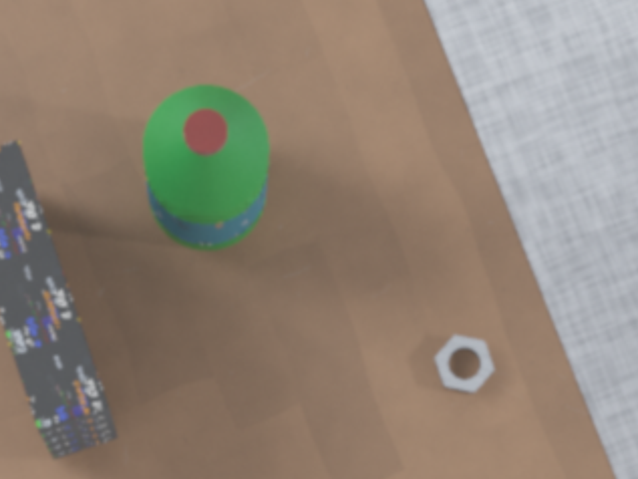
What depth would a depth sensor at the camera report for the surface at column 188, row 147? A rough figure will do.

2.9 metres

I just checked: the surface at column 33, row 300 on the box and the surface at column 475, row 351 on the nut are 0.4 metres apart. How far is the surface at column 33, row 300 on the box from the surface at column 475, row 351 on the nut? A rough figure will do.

0.4 metres

